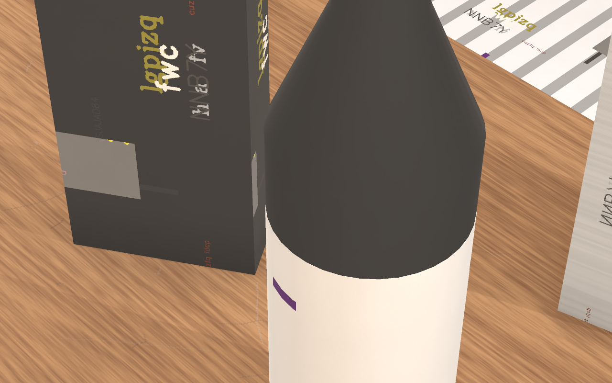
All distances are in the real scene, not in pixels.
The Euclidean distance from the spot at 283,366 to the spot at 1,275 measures 8 inches.
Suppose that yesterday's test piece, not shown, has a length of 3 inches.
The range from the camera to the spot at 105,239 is 27 inches.
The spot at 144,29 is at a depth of 23 inches.
